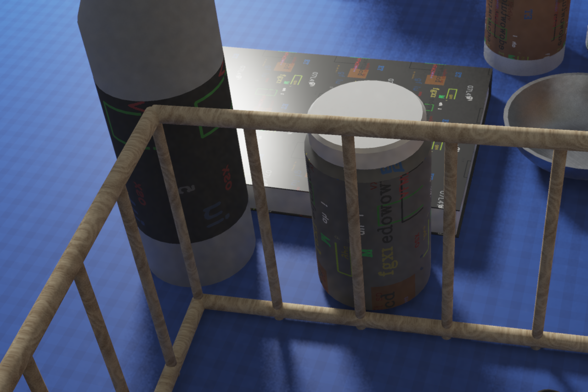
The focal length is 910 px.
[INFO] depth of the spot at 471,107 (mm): 672
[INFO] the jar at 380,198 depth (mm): 499
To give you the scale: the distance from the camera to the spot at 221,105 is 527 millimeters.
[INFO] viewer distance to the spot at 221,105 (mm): 527
